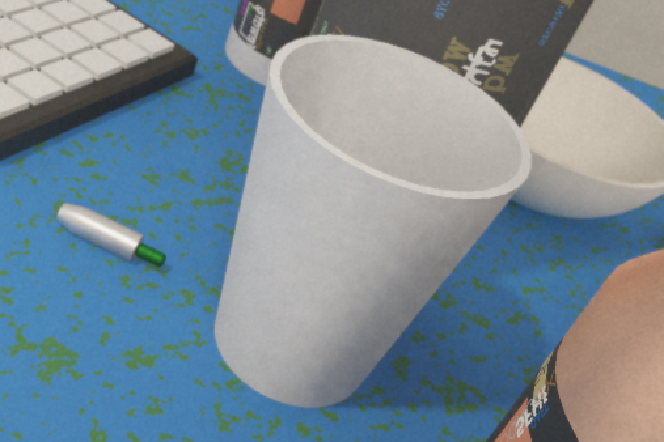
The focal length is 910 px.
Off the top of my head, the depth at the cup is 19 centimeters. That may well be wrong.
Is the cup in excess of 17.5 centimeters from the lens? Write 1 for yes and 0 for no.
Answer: 1
